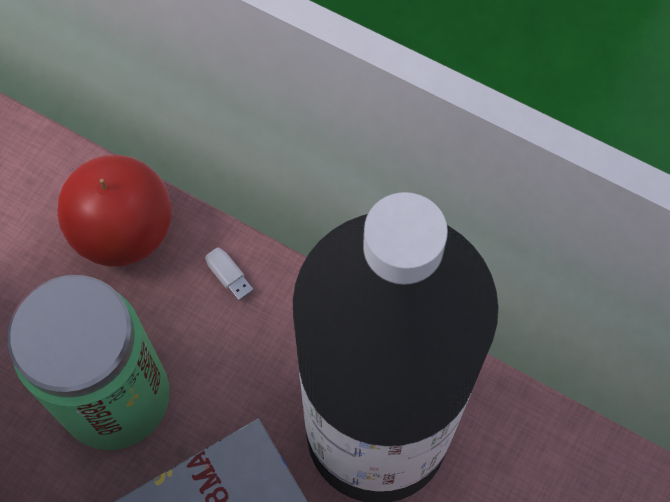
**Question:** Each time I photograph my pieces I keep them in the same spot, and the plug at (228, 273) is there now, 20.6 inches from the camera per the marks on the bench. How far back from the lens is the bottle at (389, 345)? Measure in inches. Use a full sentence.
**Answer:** The camera sees the bottle at (389, 345) at a depth of 12.4 inches.

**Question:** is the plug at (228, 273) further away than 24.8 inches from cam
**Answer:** No

